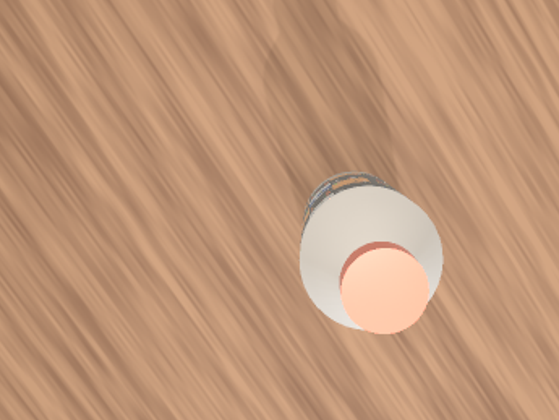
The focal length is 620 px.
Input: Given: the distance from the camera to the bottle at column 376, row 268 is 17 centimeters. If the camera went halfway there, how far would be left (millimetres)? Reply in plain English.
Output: It works out to 85 millimeters.
